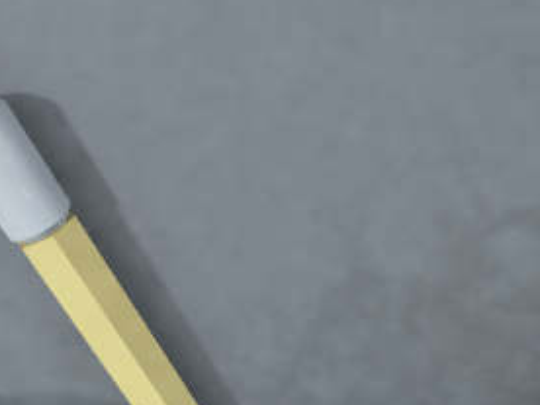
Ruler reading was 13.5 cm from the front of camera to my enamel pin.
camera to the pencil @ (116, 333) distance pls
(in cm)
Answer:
8.2 cm.
